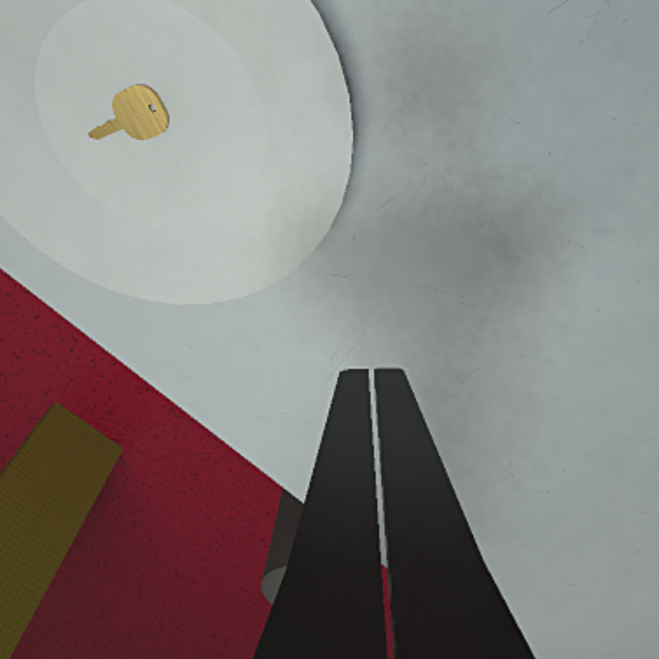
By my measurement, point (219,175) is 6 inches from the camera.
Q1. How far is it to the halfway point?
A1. 3 inches

